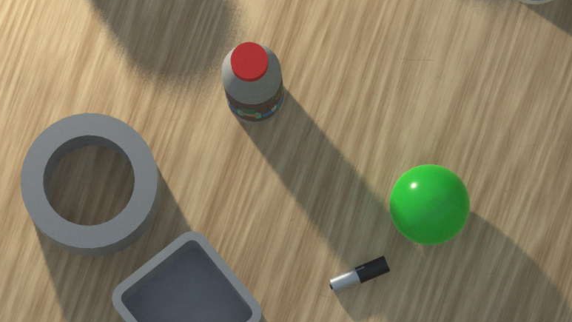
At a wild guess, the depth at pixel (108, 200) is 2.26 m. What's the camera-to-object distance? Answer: About 2.72 m from the camera.
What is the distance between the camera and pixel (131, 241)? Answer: Pixel (131, 241) sits about 2.7 m away.
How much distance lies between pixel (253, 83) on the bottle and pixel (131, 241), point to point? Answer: ~0.19 m
